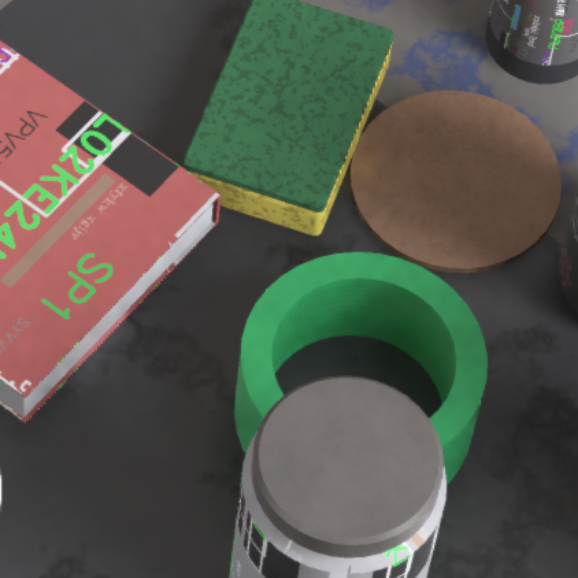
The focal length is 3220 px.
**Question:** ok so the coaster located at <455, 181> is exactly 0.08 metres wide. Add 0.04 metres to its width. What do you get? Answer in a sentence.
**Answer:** Going by the figure you gave, it's 0.12 metres.

